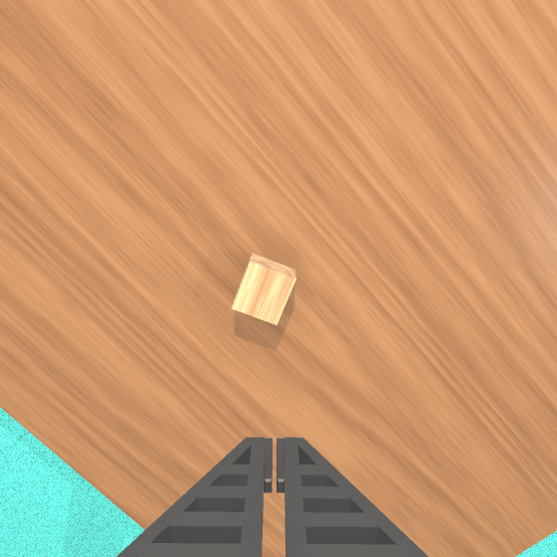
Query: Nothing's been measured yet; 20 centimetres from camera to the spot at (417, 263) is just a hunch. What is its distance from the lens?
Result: 26.5 centimetres
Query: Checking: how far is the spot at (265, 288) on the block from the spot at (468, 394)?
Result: 14.8 centimetres
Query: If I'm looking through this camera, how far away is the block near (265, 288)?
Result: 24.8 centimetres
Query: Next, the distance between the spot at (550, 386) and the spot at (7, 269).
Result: 33.5 centimetres
